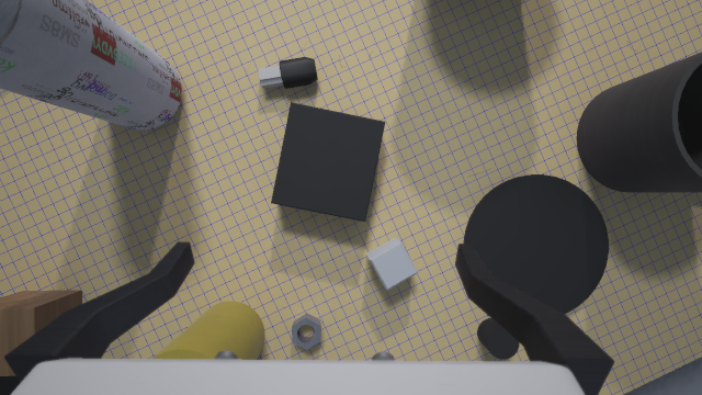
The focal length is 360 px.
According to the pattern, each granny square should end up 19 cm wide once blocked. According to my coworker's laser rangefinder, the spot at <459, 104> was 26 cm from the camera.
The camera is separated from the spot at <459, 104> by 26 cm.
